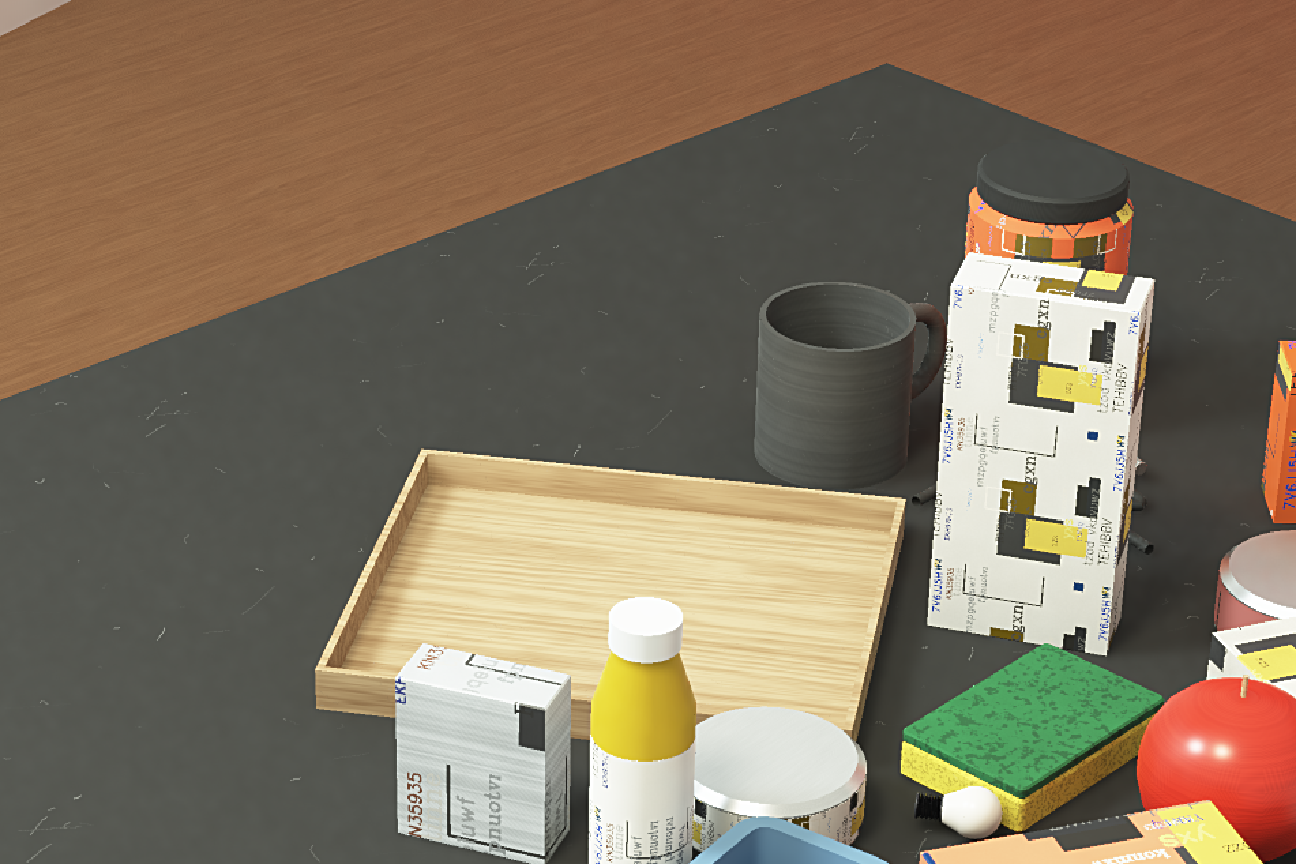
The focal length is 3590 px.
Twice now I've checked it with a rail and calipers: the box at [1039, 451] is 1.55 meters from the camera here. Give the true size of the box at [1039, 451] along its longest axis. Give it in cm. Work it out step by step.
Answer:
Depth = 155.0 cm (from the question)
Endpoints: (1016, 639), (1054, 265)
Apparent span = sqrt((1054 - 1016)^2 + (639 - 265)^2) = 376 px
Physical span = depth * apparent span / focal length = 155.0 * 376 / 3590 = 16.2 cm
